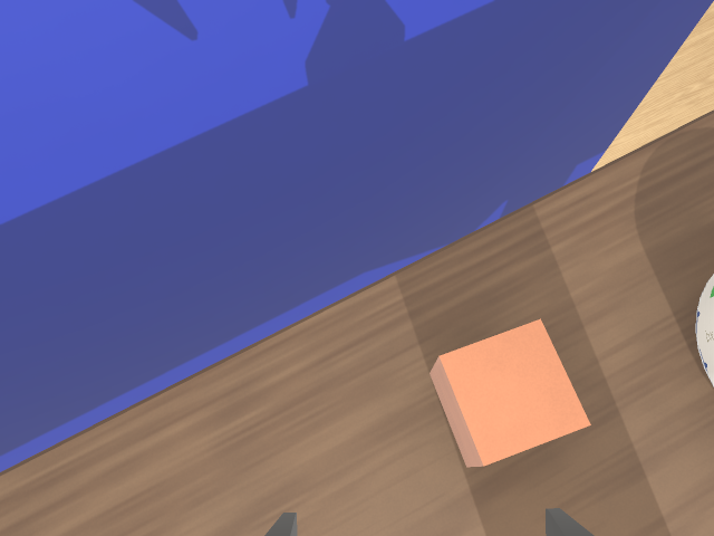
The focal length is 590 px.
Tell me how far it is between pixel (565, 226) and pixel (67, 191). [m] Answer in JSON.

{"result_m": 0.298}

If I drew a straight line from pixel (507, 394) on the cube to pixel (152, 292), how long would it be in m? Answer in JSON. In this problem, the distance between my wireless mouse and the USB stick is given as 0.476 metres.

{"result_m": 0.433}

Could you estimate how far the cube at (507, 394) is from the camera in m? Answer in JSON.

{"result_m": 0.196}

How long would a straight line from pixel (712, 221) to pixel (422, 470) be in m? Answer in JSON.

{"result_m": 0.163}

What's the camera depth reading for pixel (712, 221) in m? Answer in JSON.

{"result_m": 0.254}

